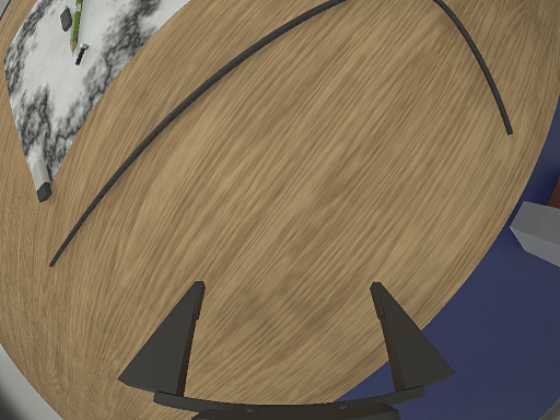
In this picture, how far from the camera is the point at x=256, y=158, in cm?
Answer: around 16.9 cm
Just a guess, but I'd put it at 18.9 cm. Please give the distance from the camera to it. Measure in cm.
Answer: around 16.9 cm
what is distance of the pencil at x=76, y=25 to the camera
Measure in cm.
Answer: around 15.9 cm
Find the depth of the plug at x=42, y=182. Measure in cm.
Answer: around 18.6 cm
